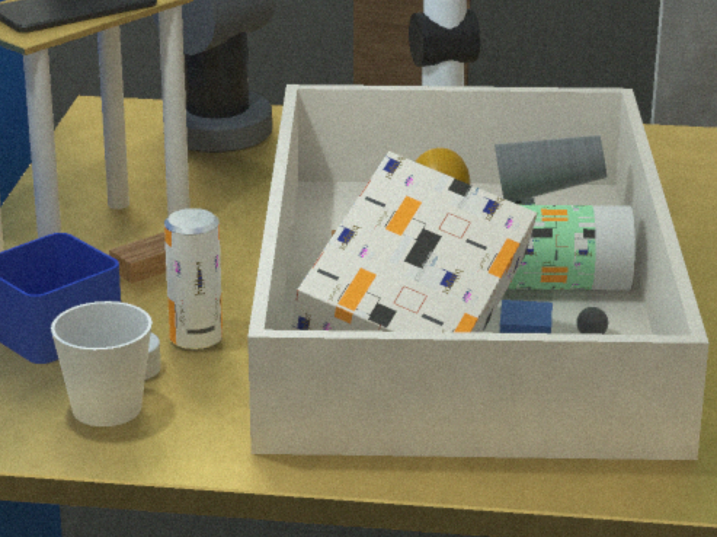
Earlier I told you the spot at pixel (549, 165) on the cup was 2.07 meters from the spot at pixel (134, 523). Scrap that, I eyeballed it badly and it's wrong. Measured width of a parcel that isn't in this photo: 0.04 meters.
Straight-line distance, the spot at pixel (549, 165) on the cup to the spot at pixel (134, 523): 1.22 meters.
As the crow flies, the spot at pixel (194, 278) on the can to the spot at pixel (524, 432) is 0.36 meters.
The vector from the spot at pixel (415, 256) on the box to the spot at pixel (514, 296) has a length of 0.24 meters.
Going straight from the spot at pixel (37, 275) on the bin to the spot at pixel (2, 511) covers 0.66 meters.
